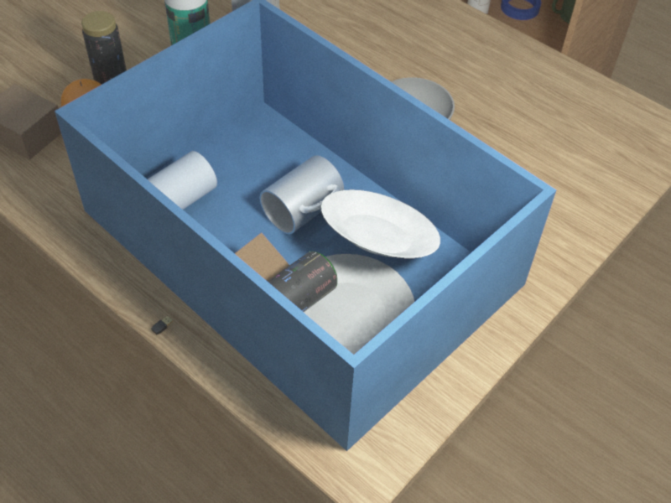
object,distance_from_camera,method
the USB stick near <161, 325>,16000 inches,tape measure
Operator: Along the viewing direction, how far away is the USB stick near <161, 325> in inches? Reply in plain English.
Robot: That 16000 inches doesn't fit this picture. I'd estimate 51.1 inches.
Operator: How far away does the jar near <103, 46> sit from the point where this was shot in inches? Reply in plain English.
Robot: Around 59.7 inches.
